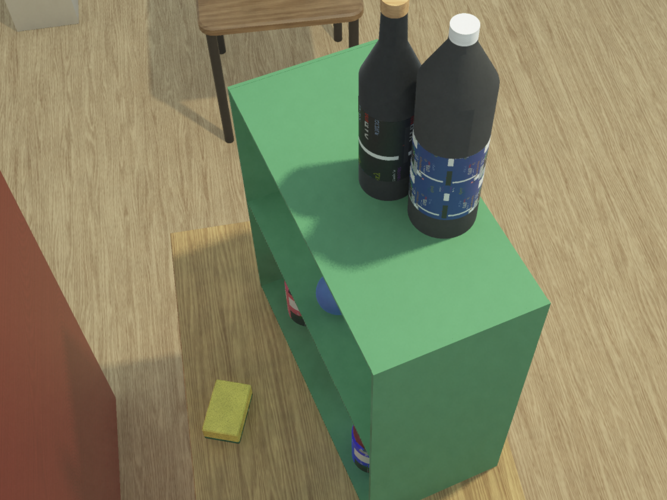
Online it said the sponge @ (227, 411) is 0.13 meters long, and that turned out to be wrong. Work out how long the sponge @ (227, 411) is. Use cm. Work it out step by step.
Distance from the camera ≈ 157.2 cm
Opposite edges: (219, 440), (234, 382)
Span in pixels = sqrt((234 - 219)^2 + (440 - 382)^2) = 60 px
Focal length ≈ 940 px
Physical span = distance from the camera * span in pixels / focal length = 157.2 * 60 / 940 = 10.0 cm
